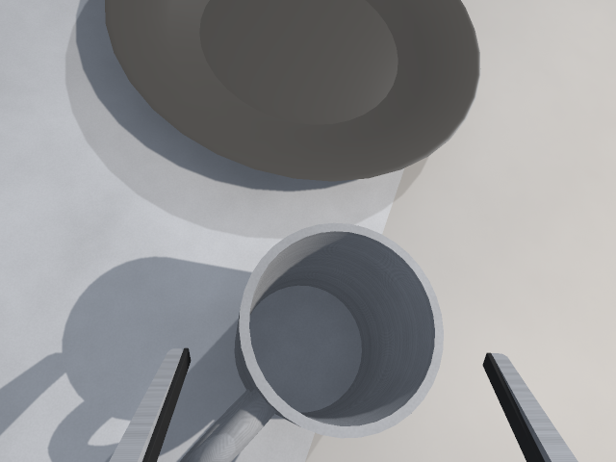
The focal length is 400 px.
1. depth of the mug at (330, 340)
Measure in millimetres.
about 198 millimeters
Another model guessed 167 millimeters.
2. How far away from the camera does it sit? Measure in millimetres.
about 198 millimeters
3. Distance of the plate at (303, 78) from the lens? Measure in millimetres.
about 255 millimeters
